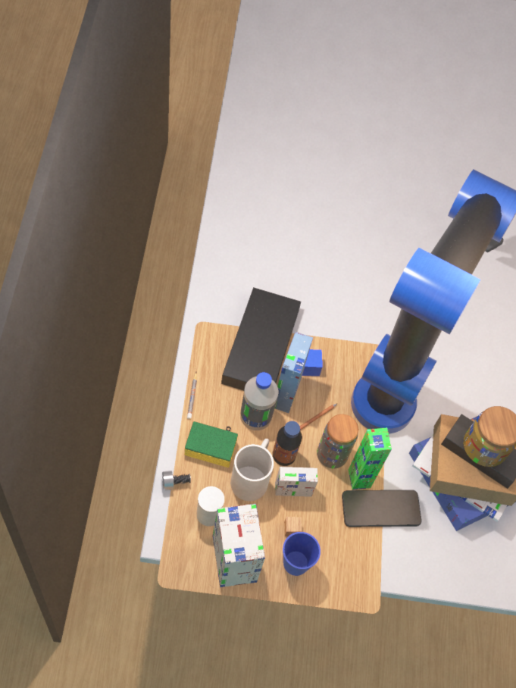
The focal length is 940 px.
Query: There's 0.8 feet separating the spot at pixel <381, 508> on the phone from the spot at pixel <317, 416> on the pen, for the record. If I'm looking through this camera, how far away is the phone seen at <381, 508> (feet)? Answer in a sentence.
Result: It's 6.5 feet away.
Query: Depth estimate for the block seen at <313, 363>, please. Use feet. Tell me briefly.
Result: Depth: 6.9 feet.
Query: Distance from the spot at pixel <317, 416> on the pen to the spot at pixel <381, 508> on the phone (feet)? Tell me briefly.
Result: According to the information above, 0.8 feet.
